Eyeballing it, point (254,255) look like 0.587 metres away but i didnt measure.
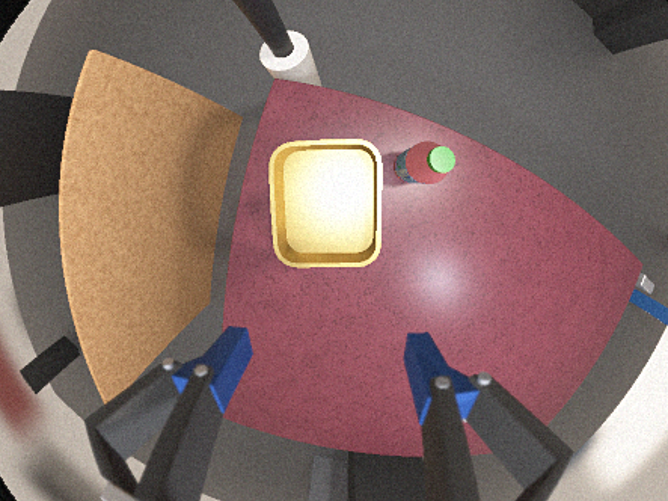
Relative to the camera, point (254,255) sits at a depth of 0.476 metres.
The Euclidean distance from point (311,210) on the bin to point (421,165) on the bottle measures 0.218 metres.
